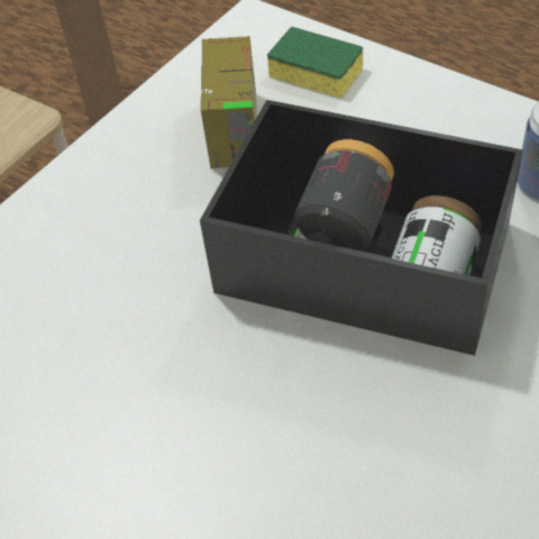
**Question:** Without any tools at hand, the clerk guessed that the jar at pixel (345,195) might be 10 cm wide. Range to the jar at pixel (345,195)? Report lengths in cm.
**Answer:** About 91.4 cm.

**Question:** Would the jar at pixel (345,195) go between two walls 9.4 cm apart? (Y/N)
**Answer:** Y.

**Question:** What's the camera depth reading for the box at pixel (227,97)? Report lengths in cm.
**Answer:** About 109.4 cm.

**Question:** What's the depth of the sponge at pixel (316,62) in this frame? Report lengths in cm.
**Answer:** About 122.9 cm.

